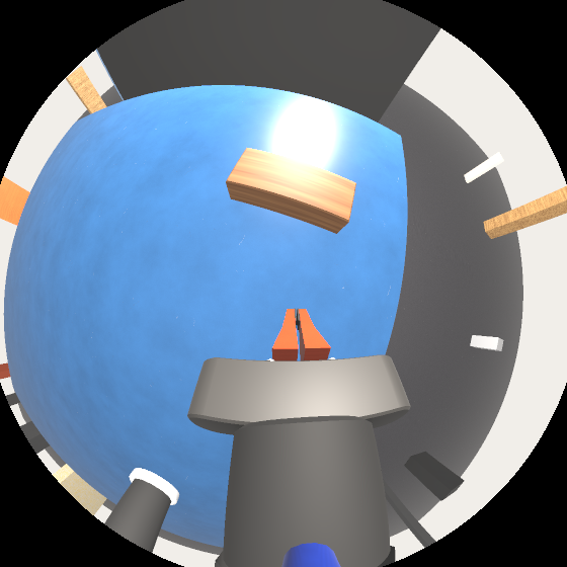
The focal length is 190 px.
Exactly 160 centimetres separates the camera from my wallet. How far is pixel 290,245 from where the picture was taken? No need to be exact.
18 centimetres.
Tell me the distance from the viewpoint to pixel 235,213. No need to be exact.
18 centimetres.
